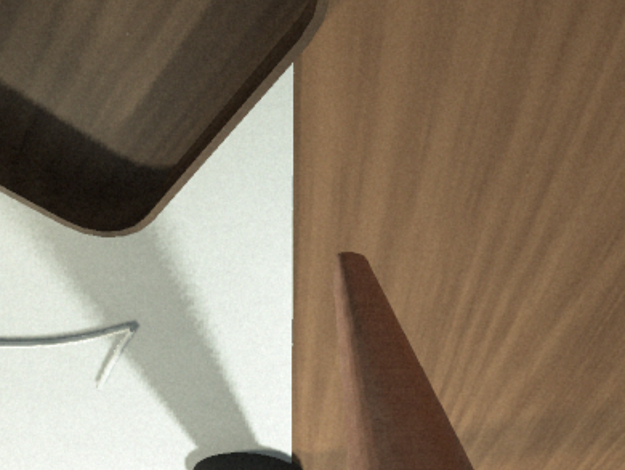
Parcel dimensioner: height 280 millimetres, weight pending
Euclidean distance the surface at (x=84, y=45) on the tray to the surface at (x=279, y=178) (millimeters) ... 84
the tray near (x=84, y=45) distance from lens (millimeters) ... 150
